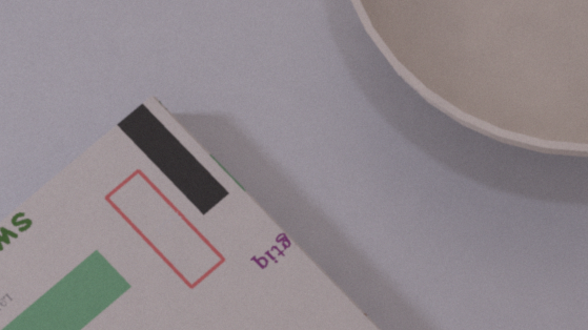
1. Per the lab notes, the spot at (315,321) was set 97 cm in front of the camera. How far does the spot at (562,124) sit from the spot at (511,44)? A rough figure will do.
4 cm
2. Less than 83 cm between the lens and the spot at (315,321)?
nope
